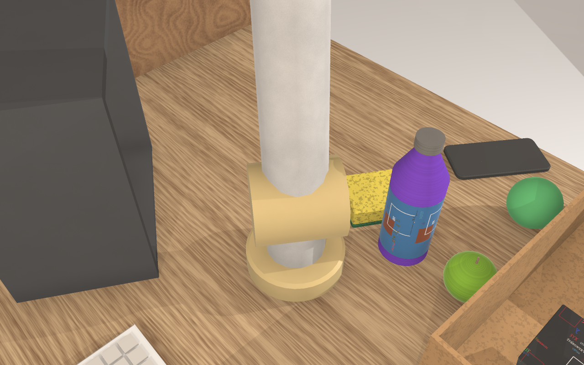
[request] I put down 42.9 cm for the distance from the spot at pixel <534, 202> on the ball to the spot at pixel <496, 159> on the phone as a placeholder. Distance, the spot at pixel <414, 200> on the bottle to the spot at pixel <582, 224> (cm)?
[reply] 28.3cm
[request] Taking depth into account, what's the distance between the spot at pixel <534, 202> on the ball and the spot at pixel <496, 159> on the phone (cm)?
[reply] 13.7cm
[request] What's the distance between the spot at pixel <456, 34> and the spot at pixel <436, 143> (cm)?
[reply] 246.5cm
